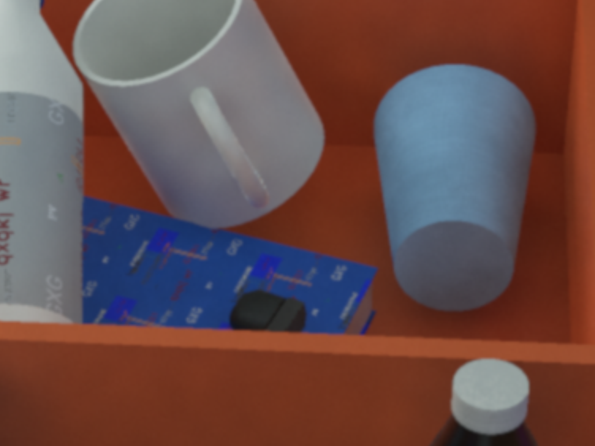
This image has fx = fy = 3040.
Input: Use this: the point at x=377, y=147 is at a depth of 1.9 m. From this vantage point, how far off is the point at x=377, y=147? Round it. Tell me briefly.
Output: The camera is 1.9 m from the point at x=377, y=147.
